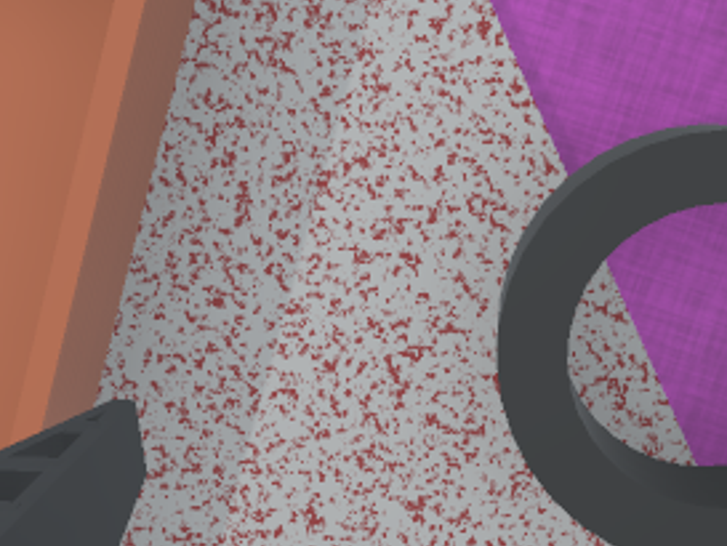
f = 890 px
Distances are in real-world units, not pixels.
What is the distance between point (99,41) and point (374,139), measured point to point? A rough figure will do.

My estimate is 8 centimeters.

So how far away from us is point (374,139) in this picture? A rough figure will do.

It's about 24 centimeters away.

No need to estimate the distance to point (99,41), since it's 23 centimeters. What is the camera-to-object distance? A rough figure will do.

That's 23 centimeters.

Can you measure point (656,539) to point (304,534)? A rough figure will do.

Straight line: 9 centimeters.

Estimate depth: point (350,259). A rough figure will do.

24 centimeters from the camera.

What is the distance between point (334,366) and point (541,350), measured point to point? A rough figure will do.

I get 6 centimeters.

